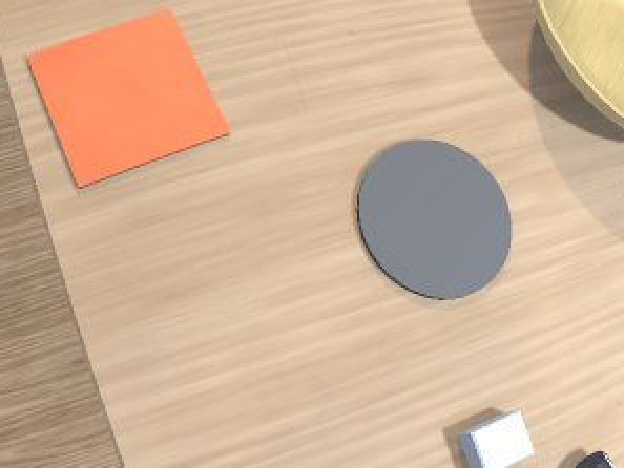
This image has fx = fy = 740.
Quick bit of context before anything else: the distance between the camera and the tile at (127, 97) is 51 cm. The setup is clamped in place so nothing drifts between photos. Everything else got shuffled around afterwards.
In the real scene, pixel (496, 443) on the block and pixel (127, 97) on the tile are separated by 35 cm, point to point.
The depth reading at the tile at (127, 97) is 51 cm.
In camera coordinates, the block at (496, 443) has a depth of 48 cm.
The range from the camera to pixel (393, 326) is 51 cm.
